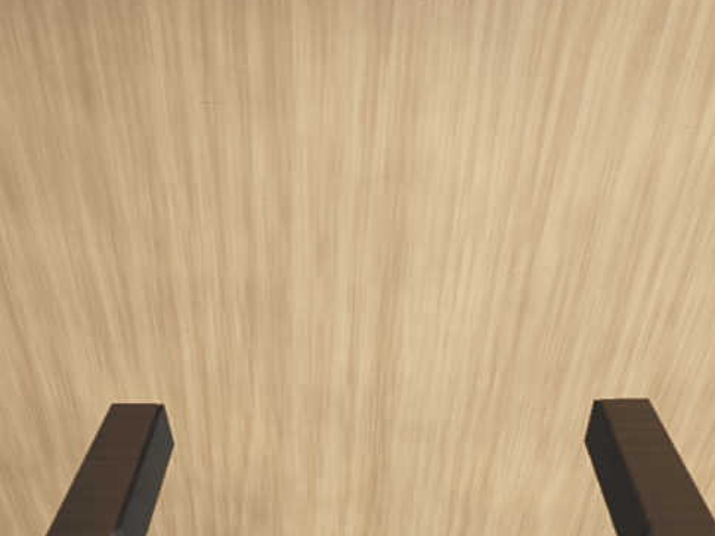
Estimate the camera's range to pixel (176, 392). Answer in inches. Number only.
12.9
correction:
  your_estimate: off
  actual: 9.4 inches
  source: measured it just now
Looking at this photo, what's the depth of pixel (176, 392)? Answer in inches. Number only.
9.4
